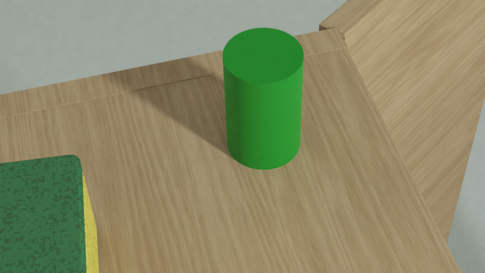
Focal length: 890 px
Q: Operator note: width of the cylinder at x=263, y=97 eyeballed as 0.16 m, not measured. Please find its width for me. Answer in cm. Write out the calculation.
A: Depth ~ 32.0 cm
Endpoints: (224, 98), (301, 98)
Apparent size = 301 - 224 = 77 px
Physical size = depth * apparent size / focal length = 32.0 * 77 / 890 = 2.8 cm
